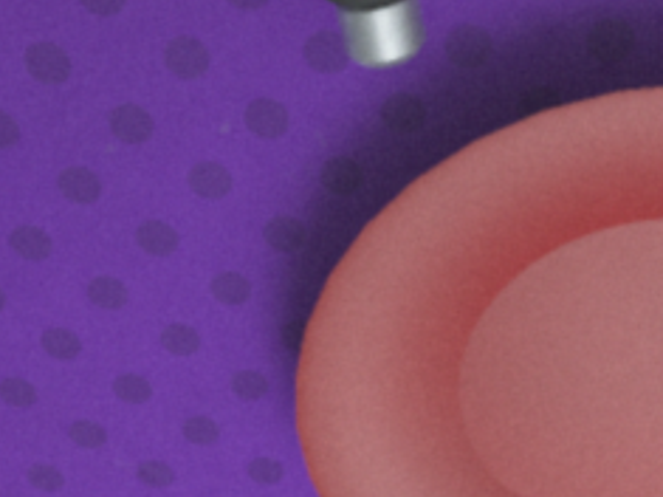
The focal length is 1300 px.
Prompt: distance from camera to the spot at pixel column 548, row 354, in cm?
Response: roughly 28.7 cm

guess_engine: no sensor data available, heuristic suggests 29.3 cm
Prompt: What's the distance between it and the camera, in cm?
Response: roughly 28.7 cm

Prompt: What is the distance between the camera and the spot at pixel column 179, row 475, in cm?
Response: roughly 32.3 cm

